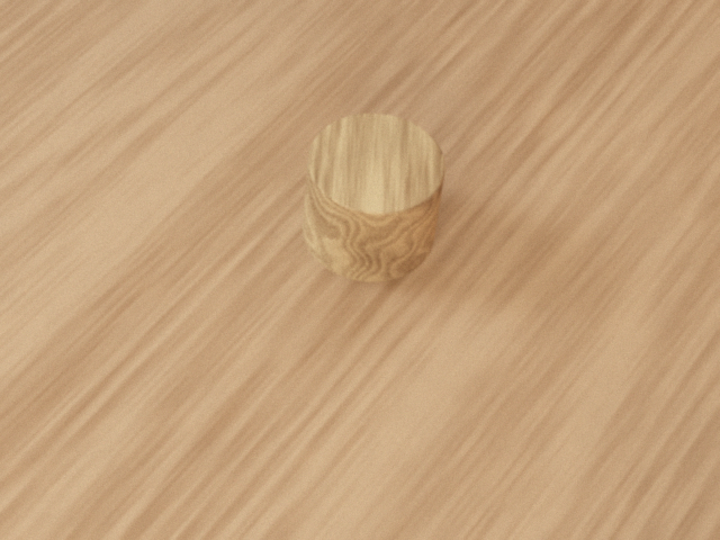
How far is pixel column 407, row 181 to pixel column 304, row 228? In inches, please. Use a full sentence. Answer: The straight-line distance between pixel column 407, row 181 and pixel column 304, row 228 is 1.4in.
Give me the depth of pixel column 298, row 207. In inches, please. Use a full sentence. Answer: Pixel column 298, row 207 has a depth from the camera of 20.4in.
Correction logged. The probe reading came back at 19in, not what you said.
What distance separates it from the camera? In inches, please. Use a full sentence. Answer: The range from the camera to pixel column 298, row 207 is 19in.
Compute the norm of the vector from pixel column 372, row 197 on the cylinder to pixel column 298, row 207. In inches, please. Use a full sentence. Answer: The vector from pixel column 372, row 197 on the cylinder to pixel column 298, row 207 has a length of 1.5in.
